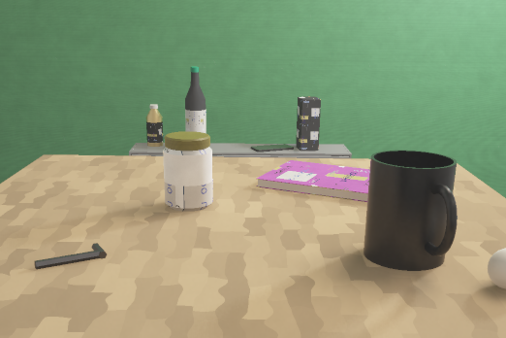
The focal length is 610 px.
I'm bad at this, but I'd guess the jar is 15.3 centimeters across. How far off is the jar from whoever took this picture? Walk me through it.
True span ≈ 6.2 cm
Edge pixels: (164, 171), (211, 171)
Apparent span = 211 - 164 = 47 px
Distance = focal length · true span / apparent span = 610 · 6.2 / 47 = 80.5 cm
